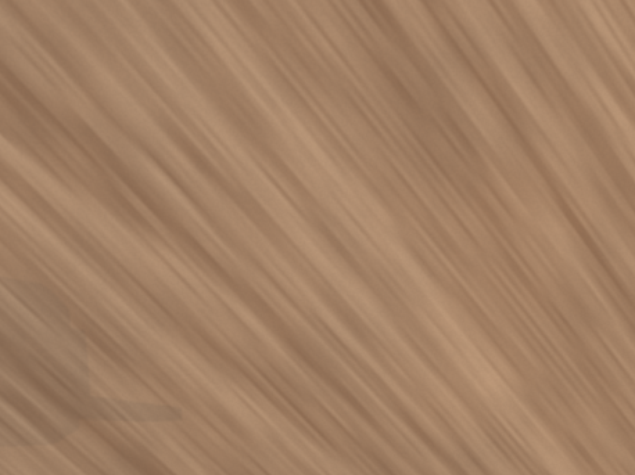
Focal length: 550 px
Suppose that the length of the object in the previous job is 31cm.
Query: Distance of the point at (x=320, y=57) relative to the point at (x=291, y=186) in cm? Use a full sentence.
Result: Measured in 3D, the distance from the point at (x=291, y=186) to the point at (x=320, y=57) is 3.8 cm.
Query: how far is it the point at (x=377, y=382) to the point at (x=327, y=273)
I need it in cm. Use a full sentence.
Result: The vector from the point at (x=377, y=382) to the point at (x=327, y=273) has a length of 4.1 cm.
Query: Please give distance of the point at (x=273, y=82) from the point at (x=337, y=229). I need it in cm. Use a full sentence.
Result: The distance from the point at (x=273, y=82) to the point at (x=337, y=229) is 4.6 cm.
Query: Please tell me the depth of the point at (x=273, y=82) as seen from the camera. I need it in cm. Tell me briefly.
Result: The depth of the point at (x=273, y=82) is 16.3 cm.
